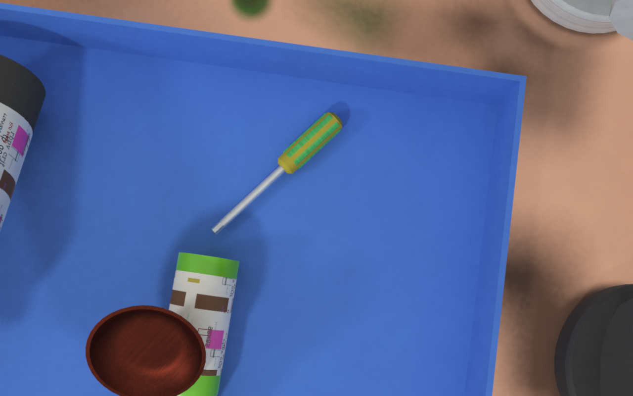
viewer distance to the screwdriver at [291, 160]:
0.601 m
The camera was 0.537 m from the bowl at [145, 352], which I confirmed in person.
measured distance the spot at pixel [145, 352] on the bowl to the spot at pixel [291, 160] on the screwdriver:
0.201 m
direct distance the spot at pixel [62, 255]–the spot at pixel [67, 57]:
0.183 m
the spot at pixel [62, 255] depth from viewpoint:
0.61 m
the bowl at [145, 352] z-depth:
0.537 m
